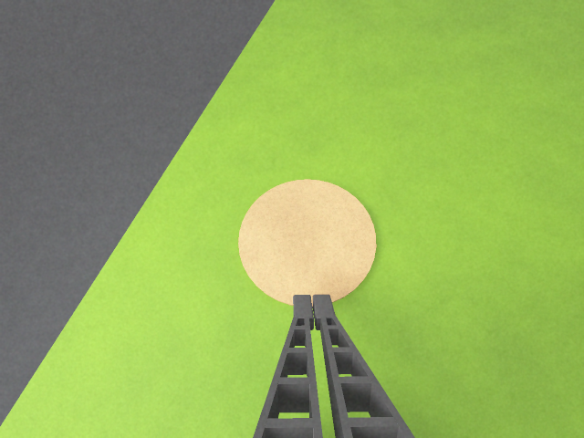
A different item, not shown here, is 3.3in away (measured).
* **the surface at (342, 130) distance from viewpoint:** 8.8in
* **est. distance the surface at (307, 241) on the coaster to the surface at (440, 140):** 6.2in
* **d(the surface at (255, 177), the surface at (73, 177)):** 55.7in
